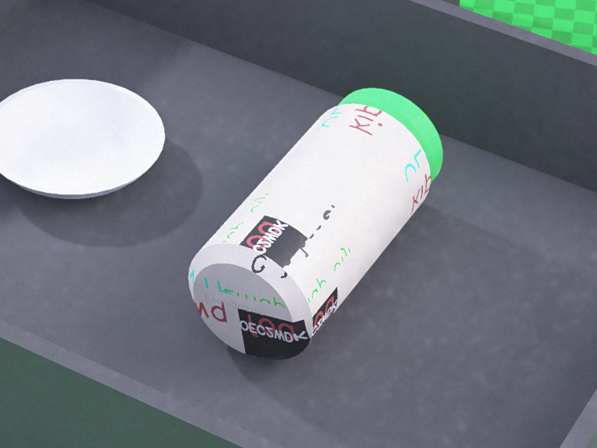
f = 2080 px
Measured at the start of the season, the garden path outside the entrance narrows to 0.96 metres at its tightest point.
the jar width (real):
0.06 metres
